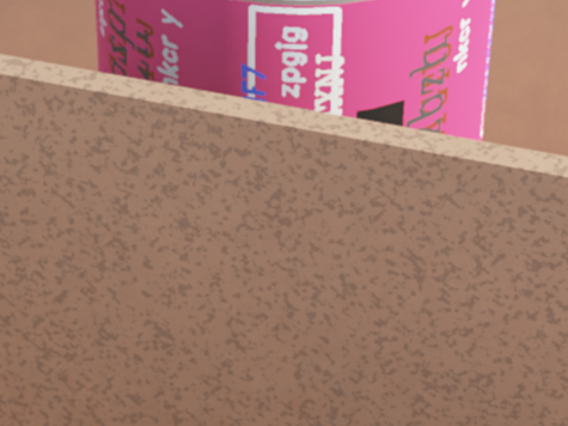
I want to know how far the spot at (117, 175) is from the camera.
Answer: 30.4 centimetres
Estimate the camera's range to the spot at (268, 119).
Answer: 29.1 centimetres
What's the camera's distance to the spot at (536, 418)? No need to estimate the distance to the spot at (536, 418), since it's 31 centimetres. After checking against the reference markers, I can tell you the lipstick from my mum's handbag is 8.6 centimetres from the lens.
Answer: 31 centimetres
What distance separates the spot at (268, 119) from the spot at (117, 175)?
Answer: 2.6 centimetres
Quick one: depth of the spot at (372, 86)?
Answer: 33.2 centimetres
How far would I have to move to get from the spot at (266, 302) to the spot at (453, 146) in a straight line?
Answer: 4.1 centimetres
